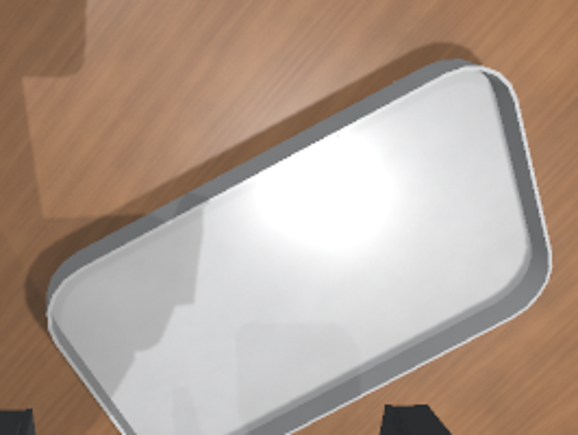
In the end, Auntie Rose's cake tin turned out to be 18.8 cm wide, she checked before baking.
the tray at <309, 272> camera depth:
36.1 cm
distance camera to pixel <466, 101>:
34.8 cm
